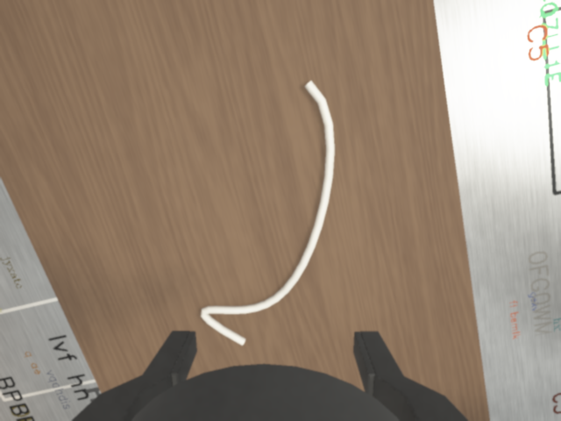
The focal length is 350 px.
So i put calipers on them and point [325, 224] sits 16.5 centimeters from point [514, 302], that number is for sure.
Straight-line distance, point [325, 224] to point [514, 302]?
16.5 centimeters
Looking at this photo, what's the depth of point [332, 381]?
7.1 centimeters
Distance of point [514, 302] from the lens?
27.4 centimeters
